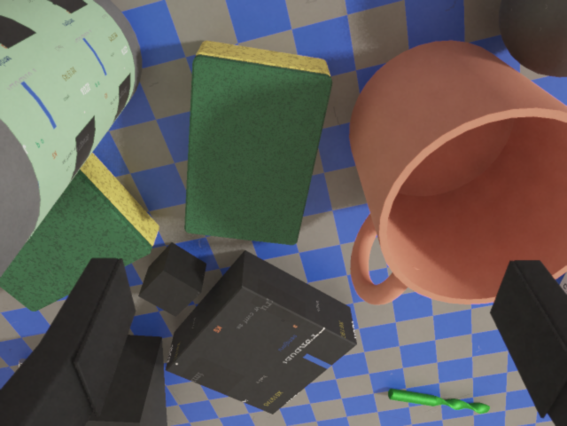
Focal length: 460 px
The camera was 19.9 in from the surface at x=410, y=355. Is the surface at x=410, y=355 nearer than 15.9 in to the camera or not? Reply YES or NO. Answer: NO
